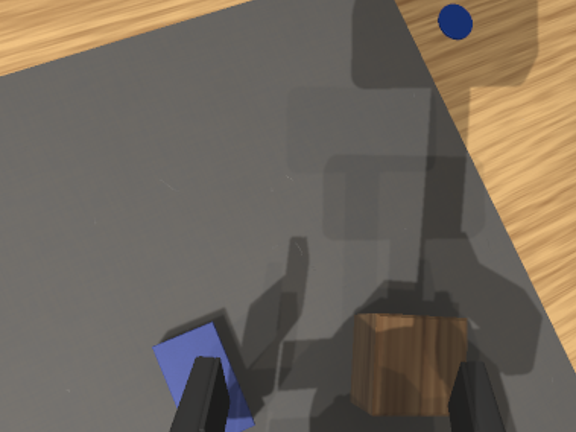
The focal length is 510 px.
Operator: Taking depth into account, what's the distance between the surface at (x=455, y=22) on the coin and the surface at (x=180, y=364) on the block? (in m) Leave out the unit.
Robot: 0.225
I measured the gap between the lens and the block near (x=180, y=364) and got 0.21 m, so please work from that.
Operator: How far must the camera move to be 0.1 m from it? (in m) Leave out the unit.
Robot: 0.11
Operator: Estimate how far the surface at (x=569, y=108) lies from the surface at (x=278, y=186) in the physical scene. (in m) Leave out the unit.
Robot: 0.172
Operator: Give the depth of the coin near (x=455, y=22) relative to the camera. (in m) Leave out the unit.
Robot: 0.276
